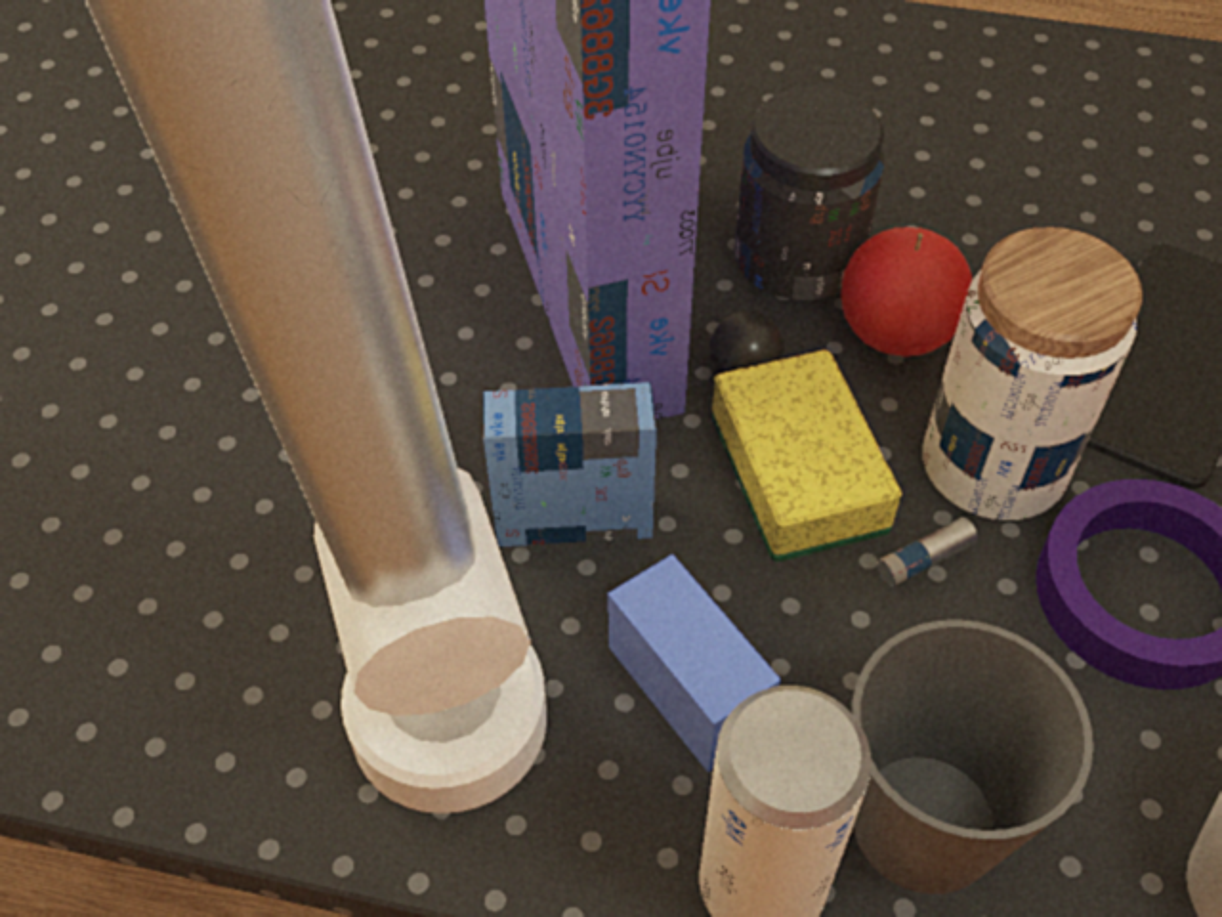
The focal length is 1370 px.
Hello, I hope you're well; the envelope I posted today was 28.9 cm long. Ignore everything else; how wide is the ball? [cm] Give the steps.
Depth ≈ 71.8 cm
Edge pixels: (708, 347), (779, 331)
Size in pixels = sqrt((779 - 708)^2 + (347 - 331)^2) = 73 px
Physical size = depth * size in pixels / focal length = 71.8 * 73 / 1370 = 3.8 cm
